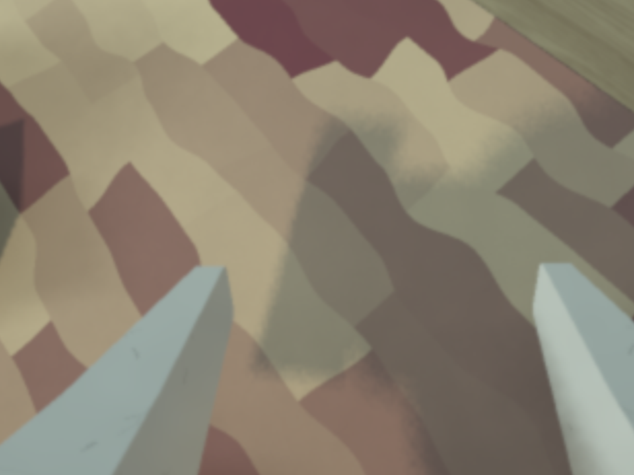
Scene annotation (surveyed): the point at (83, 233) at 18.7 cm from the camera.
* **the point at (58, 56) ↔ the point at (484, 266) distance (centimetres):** 17.2
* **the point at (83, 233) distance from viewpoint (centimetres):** 18.7
